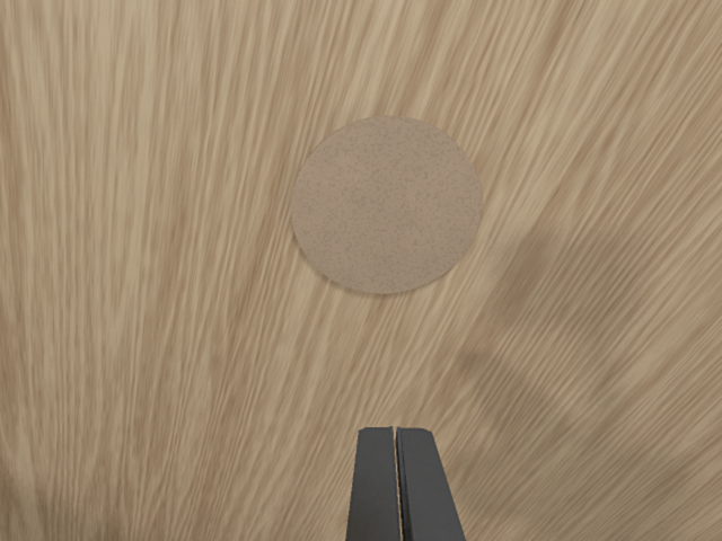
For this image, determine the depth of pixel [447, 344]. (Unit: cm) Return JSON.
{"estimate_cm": 25}
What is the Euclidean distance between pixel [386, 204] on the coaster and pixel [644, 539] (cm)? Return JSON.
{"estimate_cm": 36.1}
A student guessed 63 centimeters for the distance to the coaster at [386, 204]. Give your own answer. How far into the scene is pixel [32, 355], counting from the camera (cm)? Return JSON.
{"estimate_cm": 24.8}
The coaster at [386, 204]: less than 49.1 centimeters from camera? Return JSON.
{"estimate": true}
